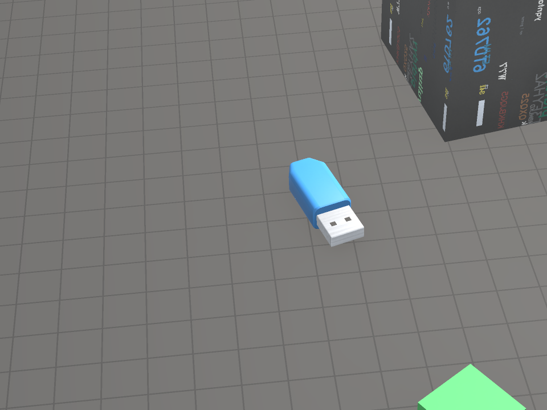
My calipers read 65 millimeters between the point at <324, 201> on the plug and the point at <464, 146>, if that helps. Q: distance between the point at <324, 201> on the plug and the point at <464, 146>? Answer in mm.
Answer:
65 millimeters
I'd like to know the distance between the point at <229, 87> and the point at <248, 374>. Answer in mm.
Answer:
142 millimeters
